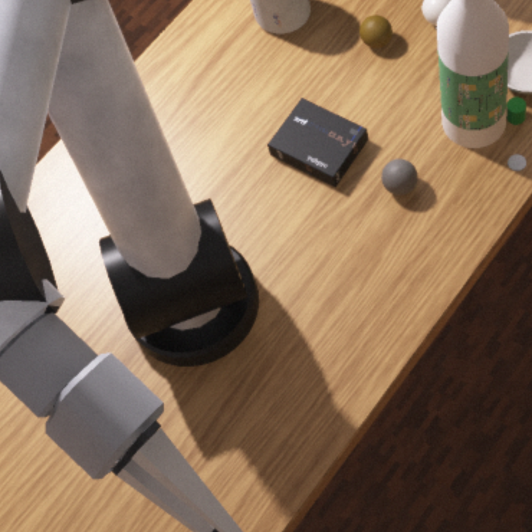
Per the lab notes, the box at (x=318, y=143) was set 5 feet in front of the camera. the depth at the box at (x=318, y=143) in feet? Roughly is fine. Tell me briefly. According to the information above, 5 feet.
